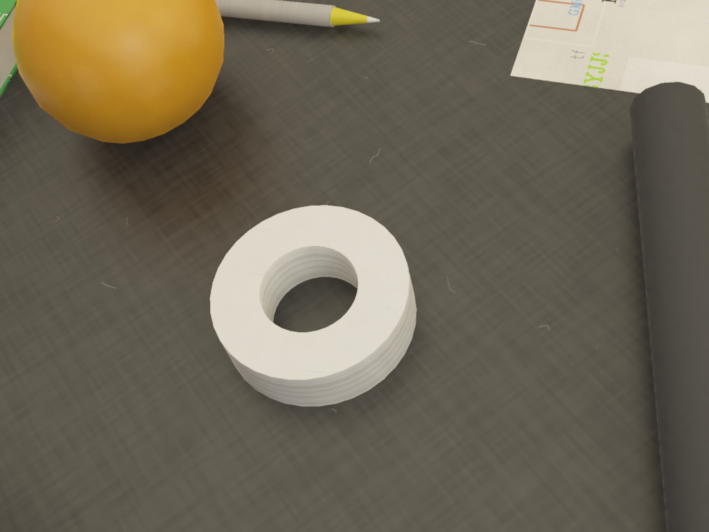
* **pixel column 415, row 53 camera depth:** 40.4 centimeters.
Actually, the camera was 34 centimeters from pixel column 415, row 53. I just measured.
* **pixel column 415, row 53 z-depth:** 34 centimeters.
